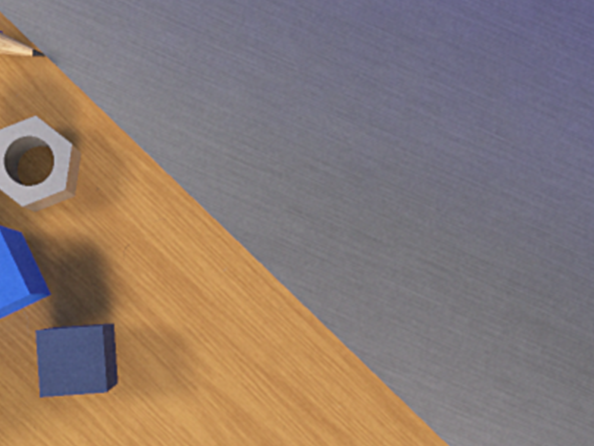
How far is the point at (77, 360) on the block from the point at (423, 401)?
As the crow flies, the point at (77, 360) on the block to the point at (423, 401) is 147mm.
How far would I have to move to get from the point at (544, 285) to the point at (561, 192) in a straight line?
Between the point at (544, 285) and the point at (561, 192), the distance is 41mm.
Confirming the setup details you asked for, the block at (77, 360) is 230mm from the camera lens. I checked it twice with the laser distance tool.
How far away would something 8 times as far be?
It works out to 1840mm.
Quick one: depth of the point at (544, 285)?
The point at (544, 285) is at a depth of 282mm.
